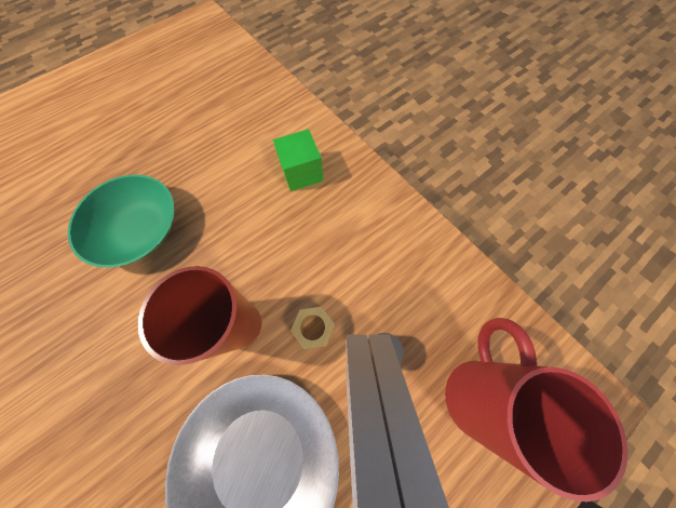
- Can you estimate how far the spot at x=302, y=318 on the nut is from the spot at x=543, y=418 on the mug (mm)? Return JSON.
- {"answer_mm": 225}
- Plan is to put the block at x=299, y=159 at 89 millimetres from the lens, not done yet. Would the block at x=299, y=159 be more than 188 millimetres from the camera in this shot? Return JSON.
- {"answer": true}
